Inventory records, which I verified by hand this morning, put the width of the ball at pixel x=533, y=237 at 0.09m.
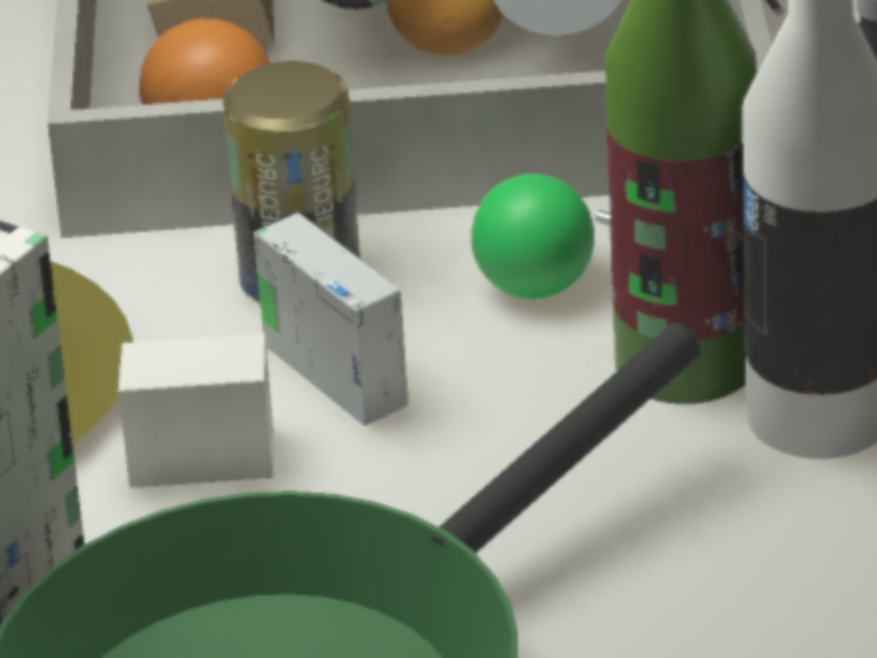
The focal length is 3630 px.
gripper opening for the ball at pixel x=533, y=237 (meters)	0.09
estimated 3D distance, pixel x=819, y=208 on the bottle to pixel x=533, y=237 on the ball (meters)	0.3
